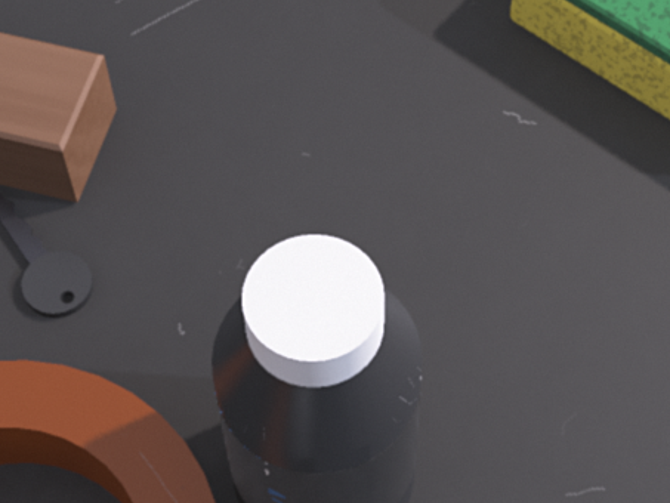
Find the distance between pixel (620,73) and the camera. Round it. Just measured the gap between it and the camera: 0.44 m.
That's 0.44 m.

